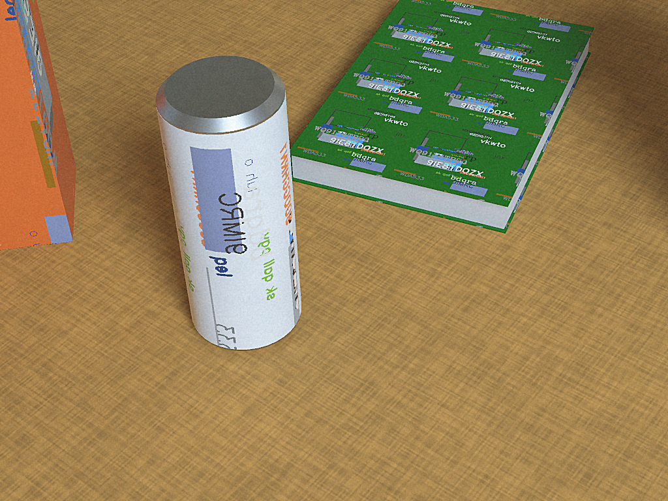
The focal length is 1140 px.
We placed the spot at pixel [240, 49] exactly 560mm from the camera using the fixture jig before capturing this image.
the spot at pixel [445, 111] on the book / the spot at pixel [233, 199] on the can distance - 160mm.
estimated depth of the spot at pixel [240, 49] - 560mm.
